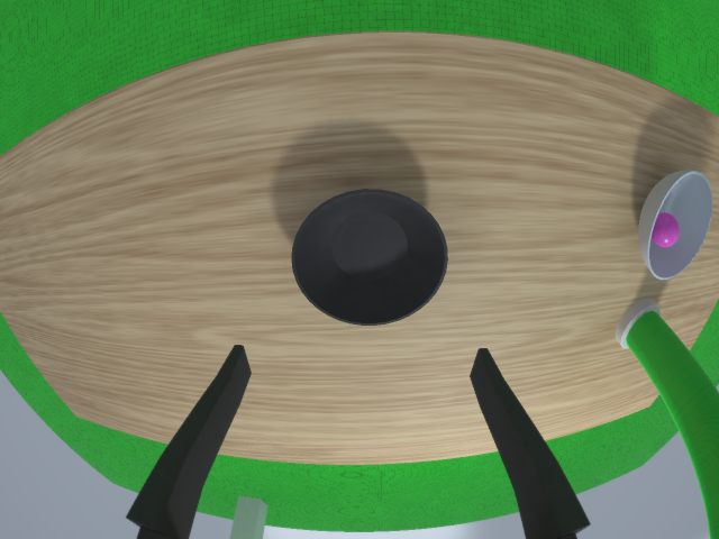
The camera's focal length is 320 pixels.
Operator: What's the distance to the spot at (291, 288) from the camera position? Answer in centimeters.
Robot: Looks like 33.4cm.
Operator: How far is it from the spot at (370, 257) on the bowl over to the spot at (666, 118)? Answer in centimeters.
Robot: They're about 39.8cm apart.
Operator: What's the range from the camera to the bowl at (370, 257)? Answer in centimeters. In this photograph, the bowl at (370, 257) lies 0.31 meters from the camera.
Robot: 31cm from the camera.
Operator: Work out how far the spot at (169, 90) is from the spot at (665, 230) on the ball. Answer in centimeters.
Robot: 55cm
